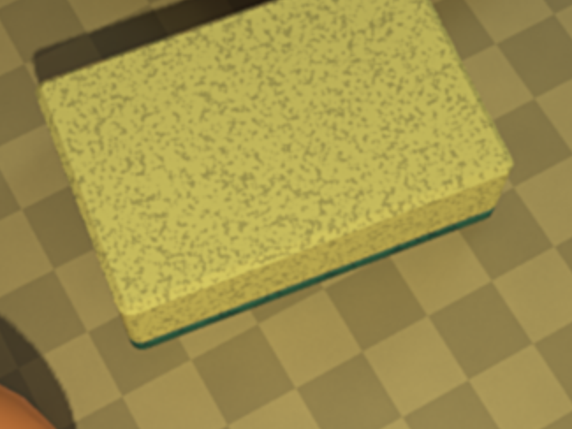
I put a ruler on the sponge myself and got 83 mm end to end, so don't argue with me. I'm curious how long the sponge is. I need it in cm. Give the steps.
True size ≈ 8.3 cm (as stated)
No estimate is needed, so the answer is 8.3 cm.
